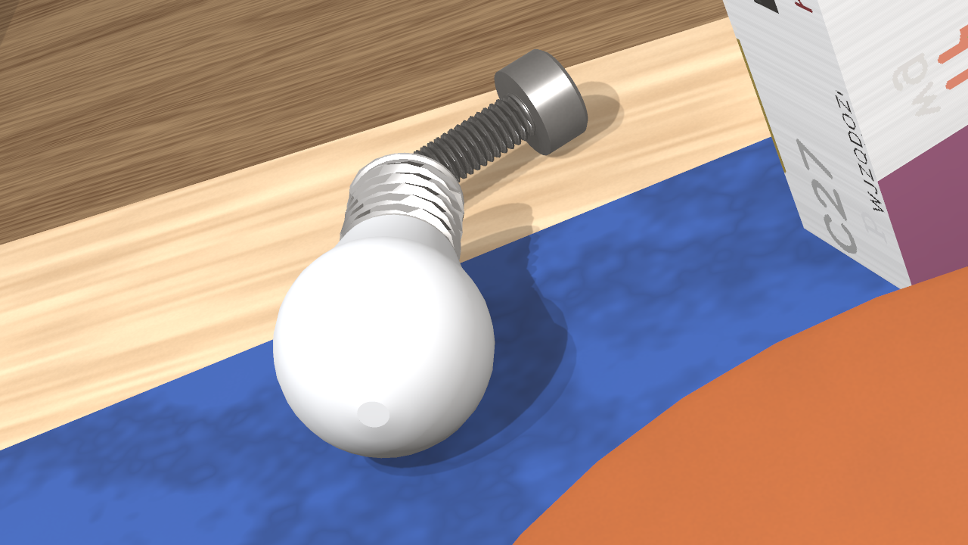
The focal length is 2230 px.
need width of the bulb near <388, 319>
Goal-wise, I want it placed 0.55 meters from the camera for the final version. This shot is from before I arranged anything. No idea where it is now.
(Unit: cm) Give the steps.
Distance ≈ 43.3 cm
Opposite edges: (273, 333), (476, 287)
Size in the image = √((476 − 273)² + (333 − 287)²) = 208 px
Physical size = distance × size in the image / focal length = 43.3 × 208 / 2230 = 4.0 cm
